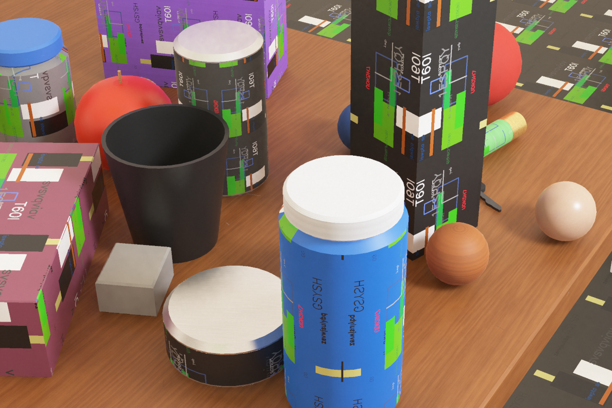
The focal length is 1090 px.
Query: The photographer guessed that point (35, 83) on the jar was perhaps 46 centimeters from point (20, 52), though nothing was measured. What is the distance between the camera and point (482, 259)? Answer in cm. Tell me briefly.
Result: I'd estimate 72.6 centimeters.
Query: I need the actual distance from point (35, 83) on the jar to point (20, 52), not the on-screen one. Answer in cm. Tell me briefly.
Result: Roughly 2.8 centimeters in a straight line.
